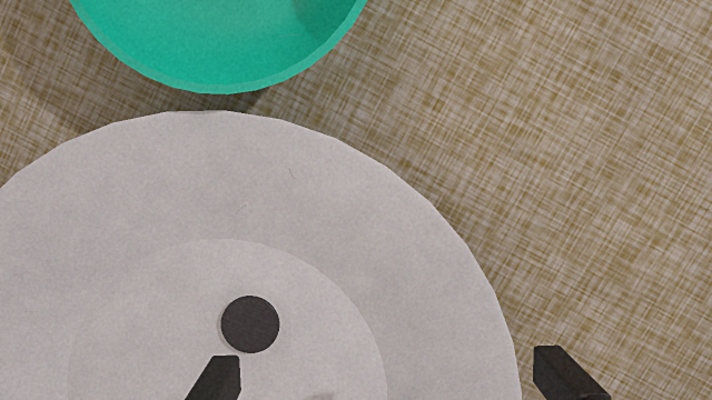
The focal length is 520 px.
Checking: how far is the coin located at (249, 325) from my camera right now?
202 mm
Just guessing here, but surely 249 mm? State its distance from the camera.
202 mm
